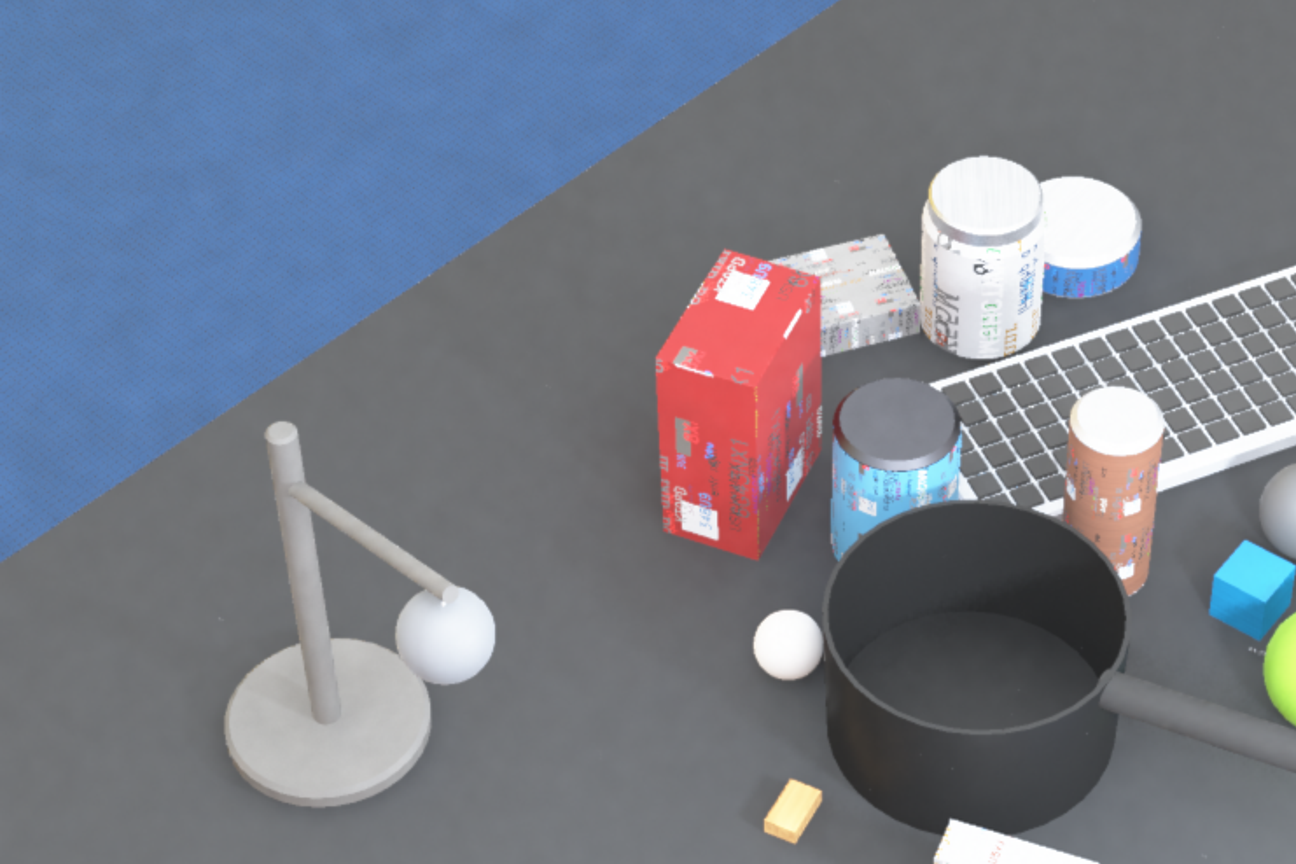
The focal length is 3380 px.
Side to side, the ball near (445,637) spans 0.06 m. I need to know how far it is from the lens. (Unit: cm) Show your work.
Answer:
Actual span ~ 6.0 cm, as given
Edge pixels: (396, 634), (494, 634)
Span in pixels = 494 - 396 = 98 px
Depth = focal length * actual span / span in pixels = 3380 * 6.0 / 98 = 206.9 cm
